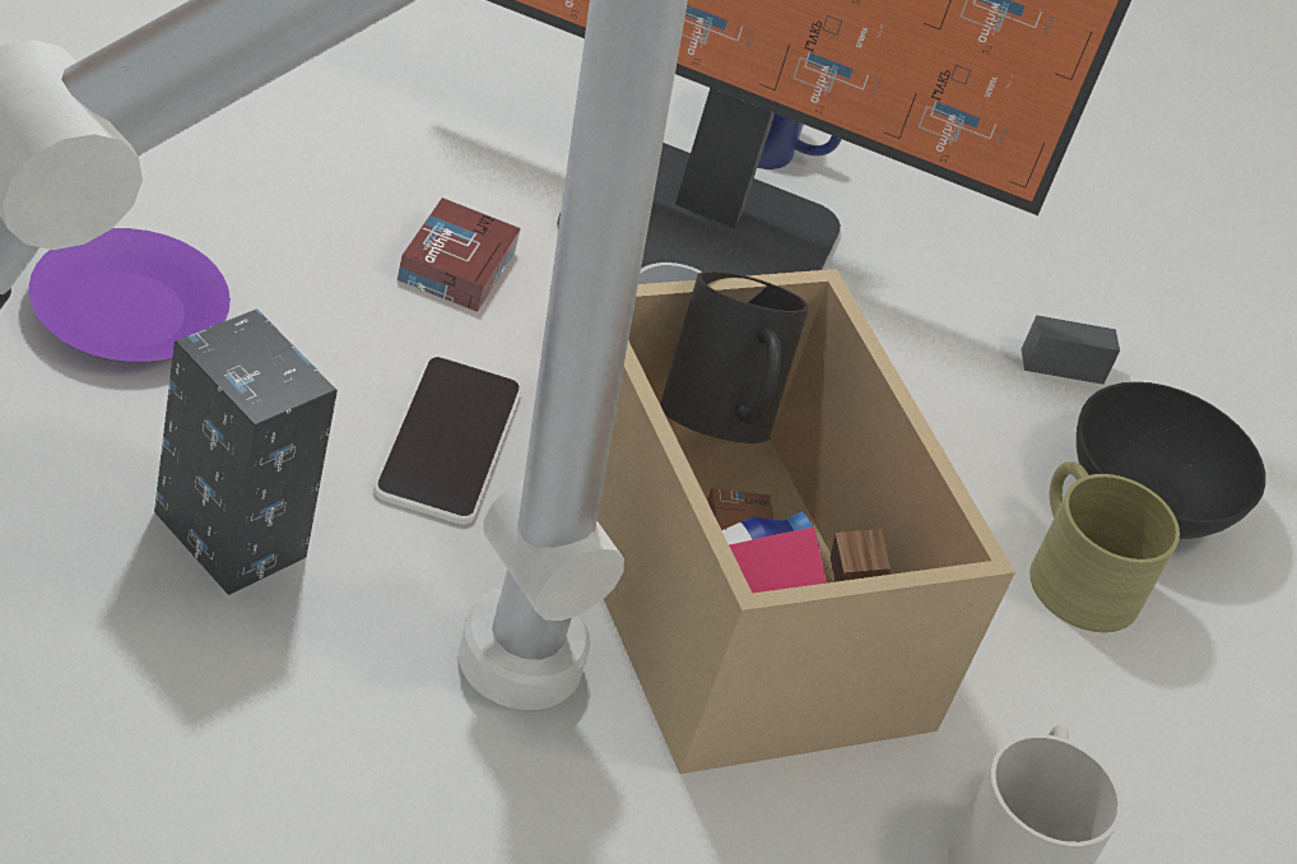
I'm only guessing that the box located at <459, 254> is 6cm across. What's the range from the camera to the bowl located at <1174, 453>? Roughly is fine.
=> ~190cm
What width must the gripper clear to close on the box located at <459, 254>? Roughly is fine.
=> ~8cm
